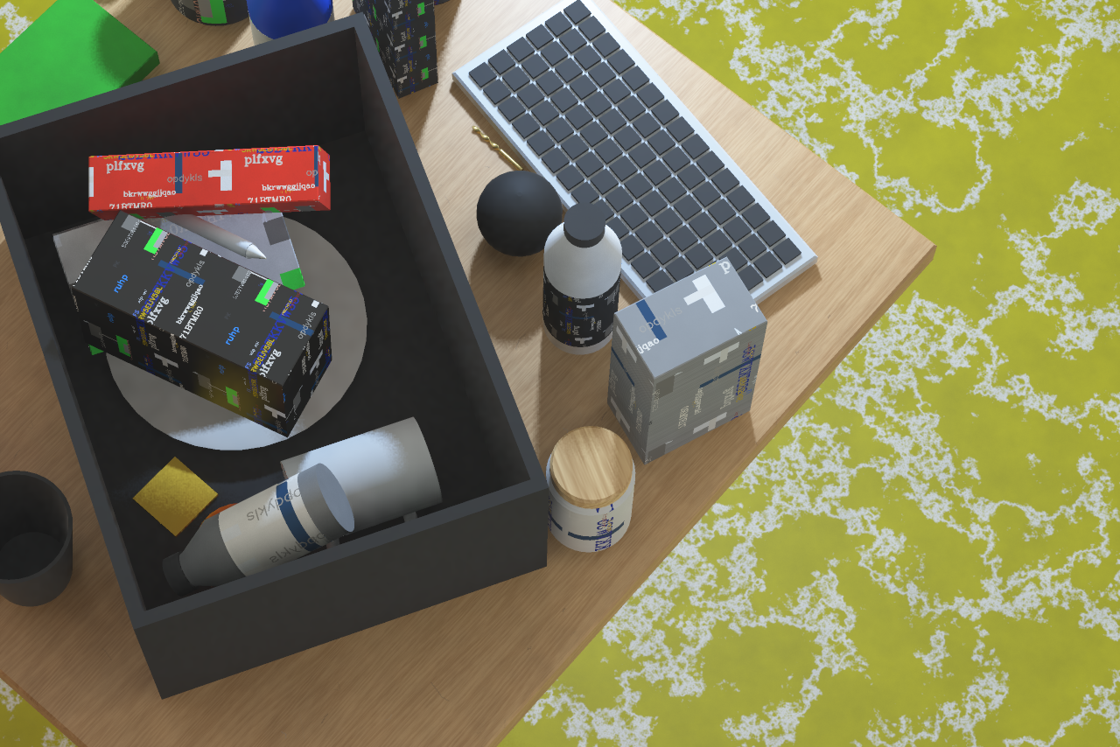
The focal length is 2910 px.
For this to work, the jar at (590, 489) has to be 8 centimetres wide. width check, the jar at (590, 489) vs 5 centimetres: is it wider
Yes.

